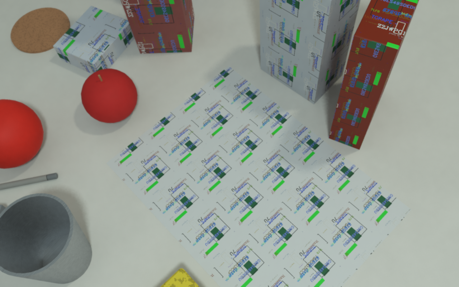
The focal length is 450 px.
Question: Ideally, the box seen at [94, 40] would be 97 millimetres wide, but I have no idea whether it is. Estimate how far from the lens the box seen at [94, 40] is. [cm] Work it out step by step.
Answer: Real size ≈ 9.4 cm
Edges: (73, 65), (118, 16)
Size in the image = √((118 - 73)² + (65 - 16)²) = 67 px
Depth = focal length × real size / size in the image = 450 × 9.4 / 67 = 63.1 cm
